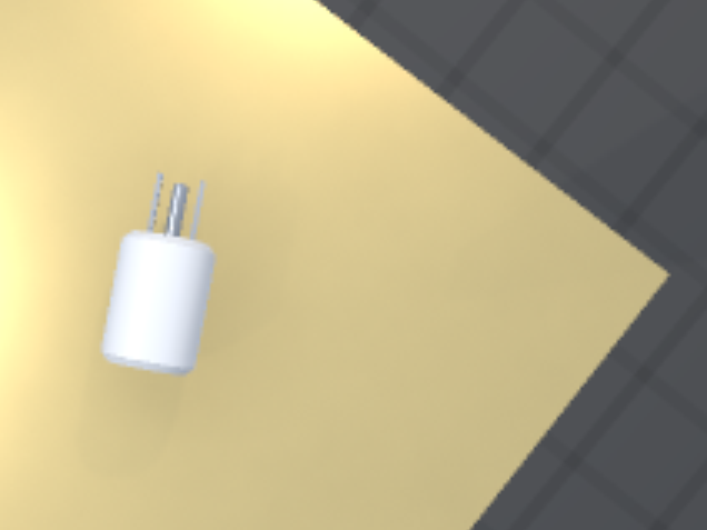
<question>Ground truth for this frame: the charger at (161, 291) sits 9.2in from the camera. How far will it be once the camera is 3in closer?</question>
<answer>6.2in</answer>
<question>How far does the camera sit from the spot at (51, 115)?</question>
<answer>~10.4in</answer>
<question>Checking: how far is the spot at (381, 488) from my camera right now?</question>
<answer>~10.9in</answer>
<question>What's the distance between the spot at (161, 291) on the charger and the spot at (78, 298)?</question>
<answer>~1.7in</answer>
